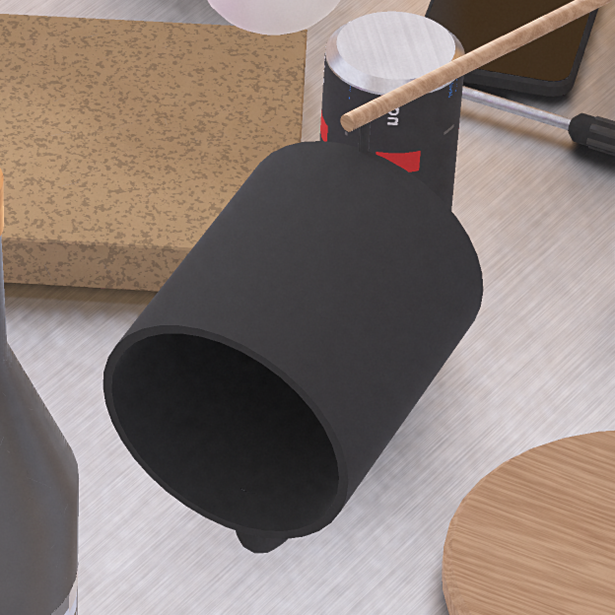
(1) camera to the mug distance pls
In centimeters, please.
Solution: 106.5 cm.
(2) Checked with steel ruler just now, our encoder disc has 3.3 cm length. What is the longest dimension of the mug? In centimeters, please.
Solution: 11.9 cm.
